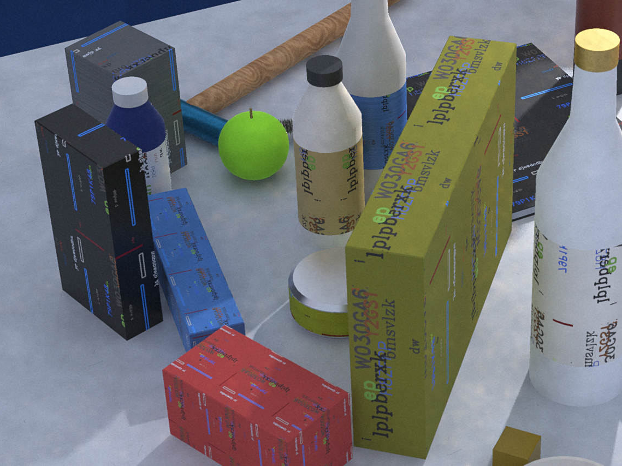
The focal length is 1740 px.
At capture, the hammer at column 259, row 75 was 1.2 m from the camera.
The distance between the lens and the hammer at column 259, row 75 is 1.2 m.
